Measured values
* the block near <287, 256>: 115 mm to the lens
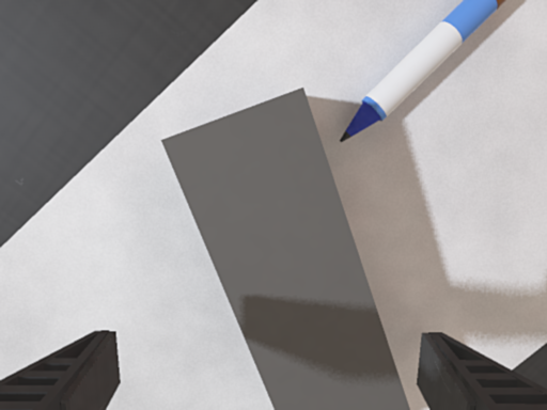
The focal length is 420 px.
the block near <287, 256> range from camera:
115 mm
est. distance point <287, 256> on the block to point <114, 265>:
67 mm
